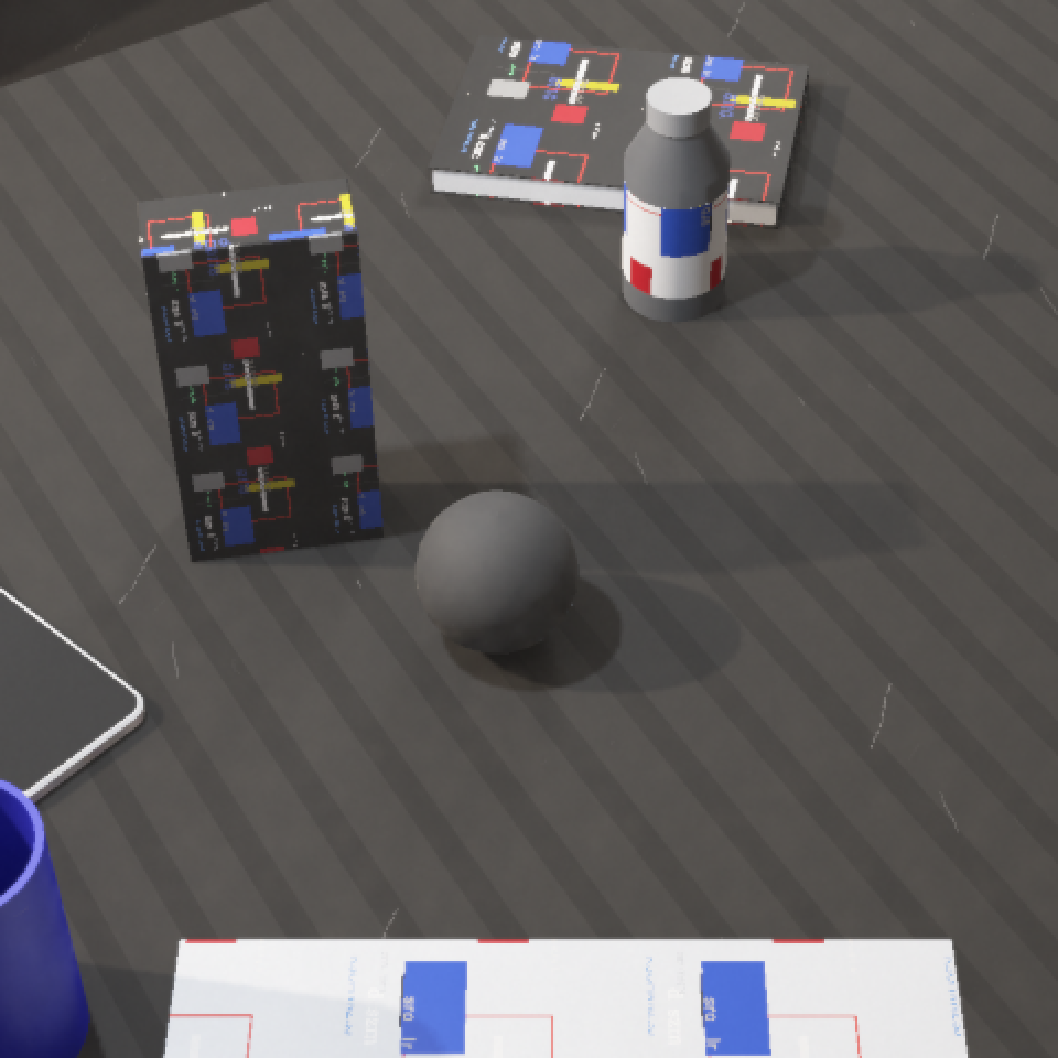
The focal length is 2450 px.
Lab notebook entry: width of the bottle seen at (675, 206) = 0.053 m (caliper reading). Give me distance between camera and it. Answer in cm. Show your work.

Real size = 5.3 cm (given)
Endpoints: (624, 199), (728, 199)
Size in pixels = 728 - 624 = 104 px
Depth = focal length * real size / size in pixels = 2450 * 5.3 / 104 = 124.9 cm
